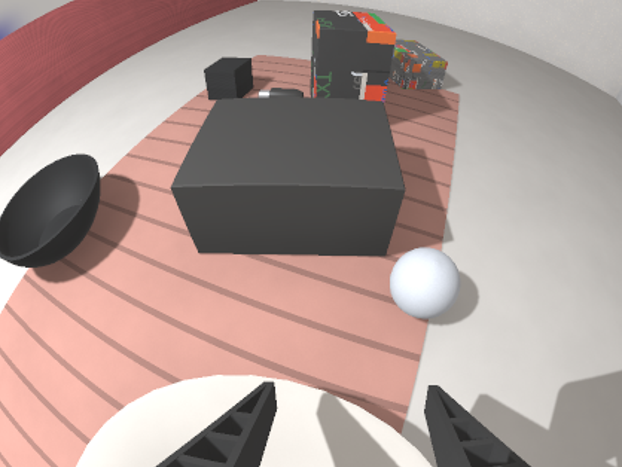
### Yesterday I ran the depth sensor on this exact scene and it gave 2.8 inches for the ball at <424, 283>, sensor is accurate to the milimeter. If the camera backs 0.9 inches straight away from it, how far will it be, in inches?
3.7 inches

